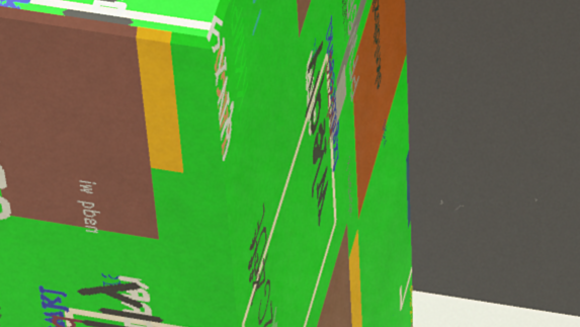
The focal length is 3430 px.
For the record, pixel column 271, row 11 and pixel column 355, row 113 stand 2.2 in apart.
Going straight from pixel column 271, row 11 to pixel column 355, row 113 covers 2.2 in.
